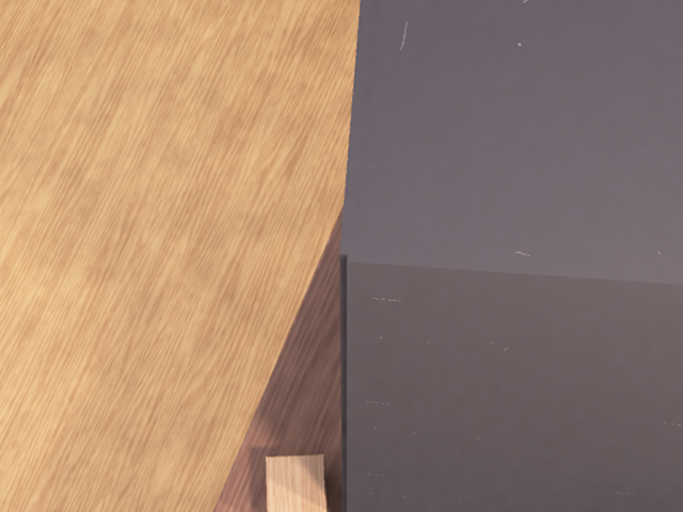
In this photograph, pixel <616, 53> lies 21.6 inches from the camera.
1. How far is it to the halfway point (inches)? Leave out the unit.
10.8
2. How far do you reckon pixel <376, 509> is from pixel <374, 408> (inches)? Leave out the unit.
8.1
